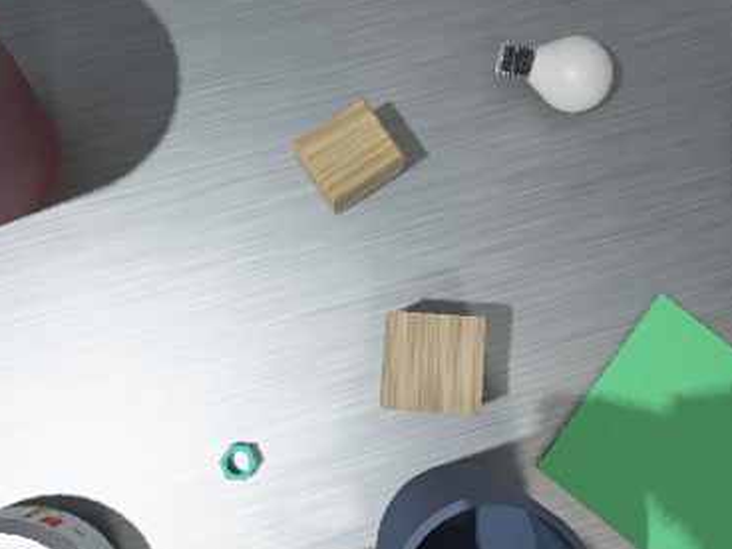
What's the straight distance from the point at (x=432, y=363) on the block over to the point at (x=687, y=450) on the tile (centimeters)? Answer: ~11.6 centimeters
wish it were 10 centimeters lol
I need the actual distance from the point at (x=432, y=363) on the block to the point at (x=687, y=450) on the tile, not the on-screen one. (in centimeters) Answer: ~11.6 centimeters
